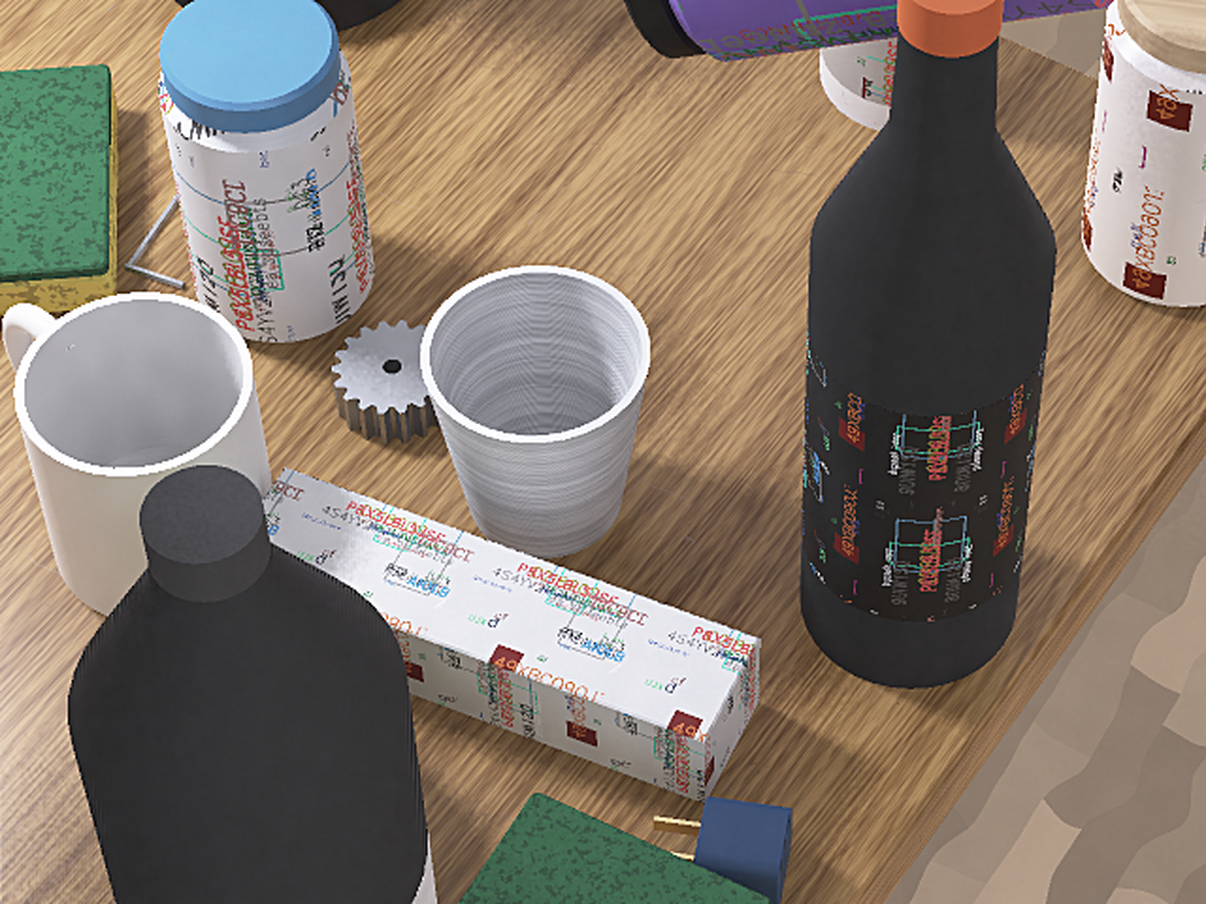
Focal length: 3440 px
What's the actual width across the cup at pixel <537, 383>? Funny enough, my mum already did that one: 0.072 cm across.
0.072 cm can't be right. It looks like about 0.072 meters.
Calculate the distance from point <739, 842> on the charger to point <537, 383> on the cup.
0.201 meters
